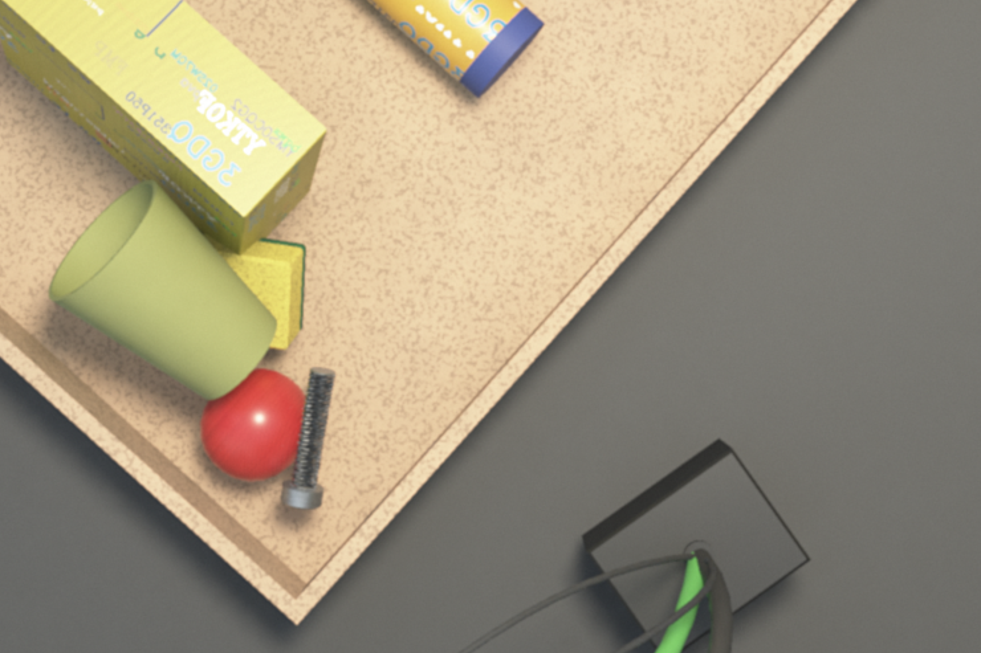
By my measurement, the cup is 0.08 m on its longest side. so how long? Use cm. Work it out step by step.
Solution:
Actual span = 8.0 cm (from the question)
There's nothing to calculate: the length is 8.0 cm.
